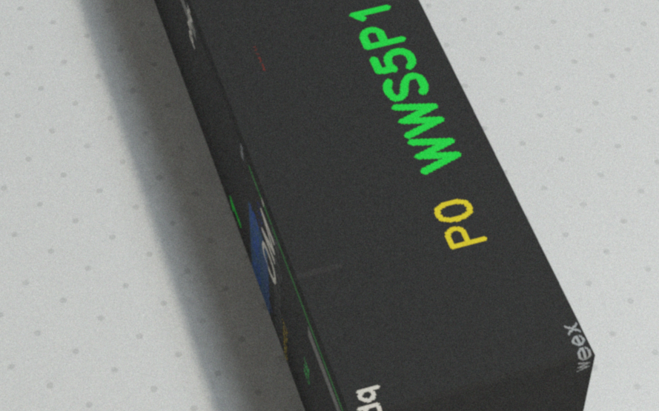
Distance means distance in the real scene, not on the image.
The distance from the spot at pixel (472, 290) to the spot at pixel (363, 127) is 1.9 inches.
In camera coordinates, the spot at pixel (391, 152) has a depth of 14.8 inches.
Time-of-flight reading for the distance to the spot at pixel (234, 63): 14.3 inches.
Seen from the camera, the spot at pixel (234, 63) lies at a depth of 14.3 inches.
